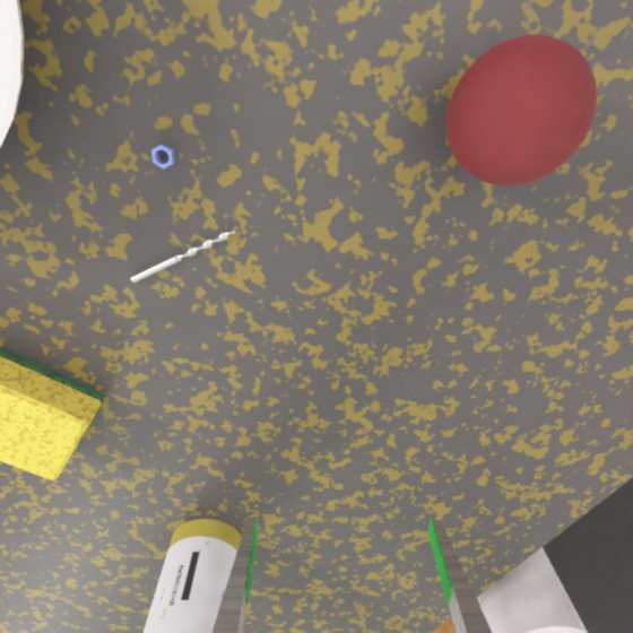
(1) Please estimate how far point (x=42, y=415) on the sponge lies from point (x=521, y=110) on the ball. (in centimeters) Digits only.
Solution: 28.5
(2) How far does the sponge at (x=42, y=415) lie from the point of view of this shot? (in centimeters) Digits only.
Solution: 24.2
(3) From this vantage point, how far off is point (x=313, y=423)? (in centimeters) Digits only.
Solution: 28.8
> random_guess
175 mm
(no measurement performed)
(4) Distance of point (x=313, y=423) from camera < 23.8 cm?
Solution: No.
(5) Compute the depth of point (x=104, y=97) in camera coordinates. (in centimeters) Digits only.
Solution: 19.3
